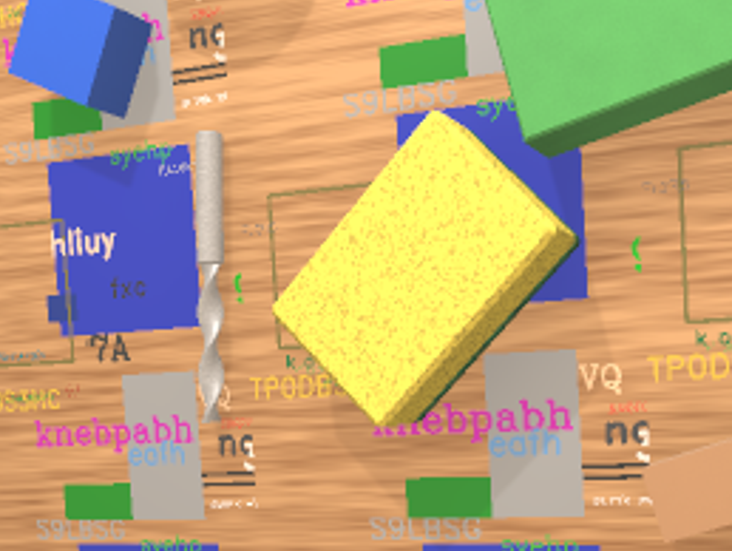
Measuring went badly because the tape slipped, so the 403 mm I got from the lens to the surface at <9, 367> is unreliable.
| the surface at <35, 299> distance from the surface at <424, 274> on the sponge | 192 mm |
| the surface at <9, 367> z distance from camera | 437 mm |
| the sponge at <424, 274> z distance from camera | 317 mm |
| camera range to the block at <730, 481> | 278 mm |
